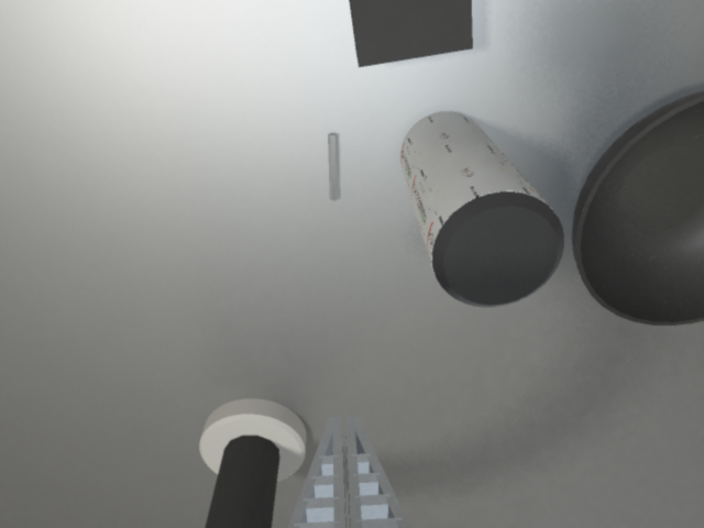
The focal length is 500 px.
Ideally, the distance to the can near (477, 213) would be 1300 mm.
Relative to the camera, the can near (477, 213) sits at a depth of 186 mm.
